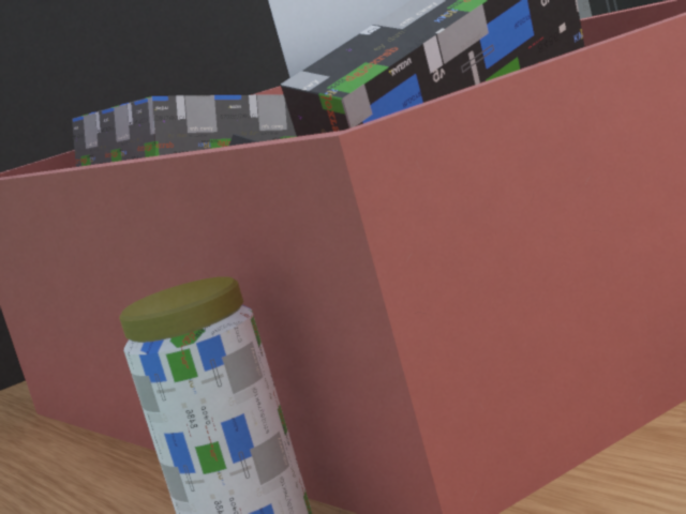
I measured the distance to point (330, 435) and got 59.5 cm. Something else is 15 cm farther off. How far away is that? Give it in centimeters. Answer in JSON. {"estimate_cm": 74.5}
